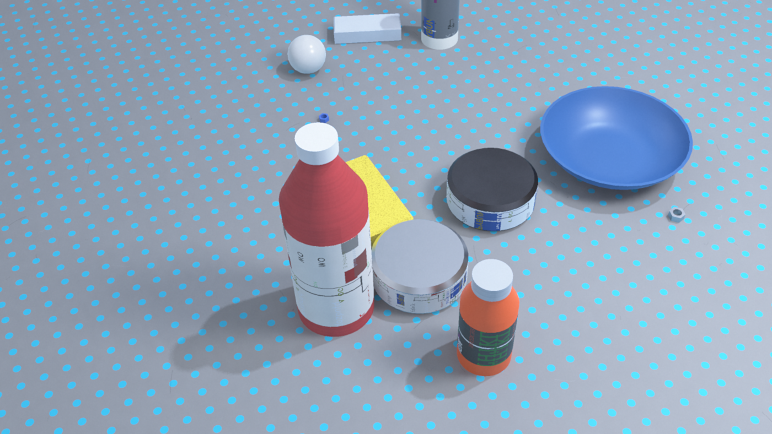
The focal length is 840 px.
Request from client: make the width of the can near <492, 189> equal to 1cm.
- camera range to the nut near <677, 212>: 79cm.
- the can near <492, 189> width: 8.3cm.
